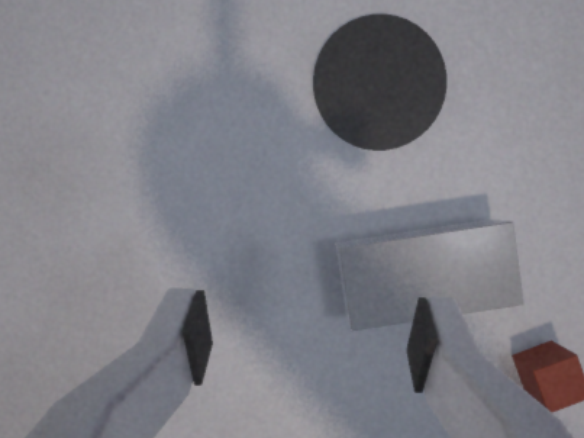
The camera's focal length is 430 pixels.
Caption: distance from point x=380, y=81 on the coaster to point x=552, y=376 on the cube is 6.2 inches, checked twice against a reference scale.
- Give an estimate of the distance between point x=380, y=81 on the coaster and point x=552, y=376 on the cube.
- 6.2 inches
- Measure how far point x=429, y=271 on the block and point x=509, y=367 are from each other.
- 3 inches
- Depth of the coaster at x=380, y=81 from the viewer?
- 8 inches
